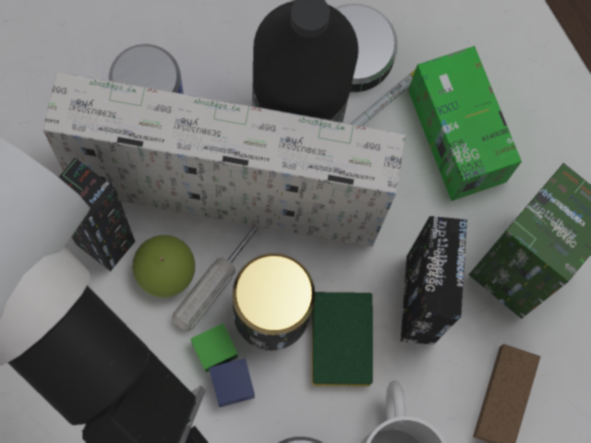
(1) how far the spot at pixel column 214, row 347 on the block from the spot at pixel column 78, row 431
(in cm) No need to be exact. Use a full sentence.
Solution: The distance from the spot at pixel column 214, row 347 on the block to the spot at pixel column 78, row 431 is 15 centimeters.
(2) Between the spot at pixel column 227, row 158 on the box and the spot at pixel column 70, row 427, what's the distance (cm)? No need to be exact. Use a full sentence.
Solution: The straight-line distance between the spot at pixel column 227, row 158 on the box and the spot at pixel column 70, row 427 is 33 centimeters.
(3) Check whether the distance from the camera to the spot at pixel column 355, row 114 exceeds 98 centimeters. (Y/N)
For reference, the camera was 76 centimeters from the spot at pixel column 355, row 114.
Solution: N
